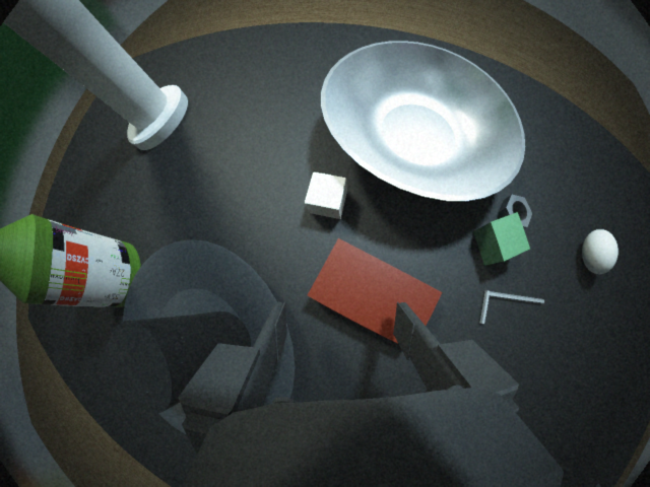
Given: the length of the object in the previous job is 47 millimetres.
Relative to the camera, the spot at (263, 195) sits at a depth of 190 millimetres.
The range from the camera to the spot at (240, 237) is 185 millimetres.
